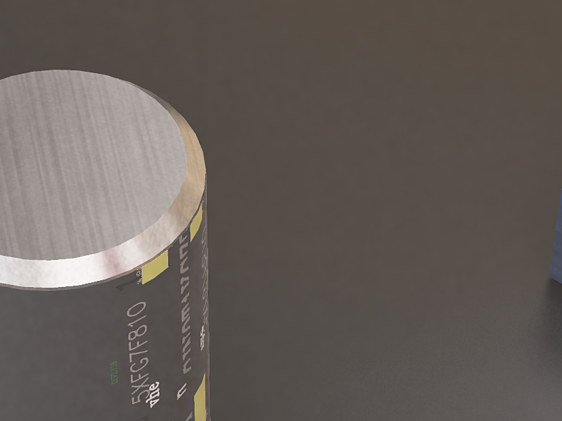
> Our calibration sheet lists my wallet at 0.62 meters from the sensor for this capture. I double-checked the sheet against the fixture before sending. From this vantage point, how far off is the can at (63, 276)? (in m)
0.472
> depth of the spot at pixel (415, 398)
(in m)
0.604
